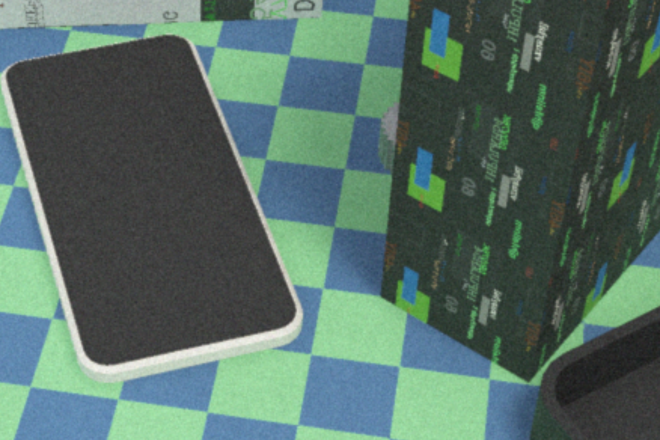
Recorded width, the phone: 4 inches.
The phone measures 4 inches across.
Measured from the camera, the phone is 31.7 inches away.
